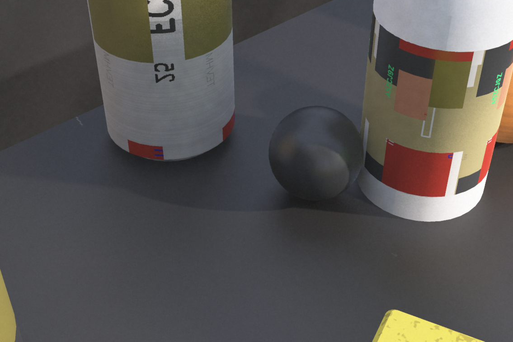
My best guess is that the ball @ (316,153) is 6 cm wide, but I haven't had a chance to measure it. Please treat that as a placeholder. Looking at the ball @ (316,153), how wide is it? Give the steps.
Distance from the camera ≈ 34.3 cm
Edge pixels: (268, 153), (363, 153)
Size in the image = 363 - 268 = 95 px
Focal length ≈ 780 px
Real size = distance from the camera × size in the image / focal length = 34.3 × 95 / 780 = 4.2 cm
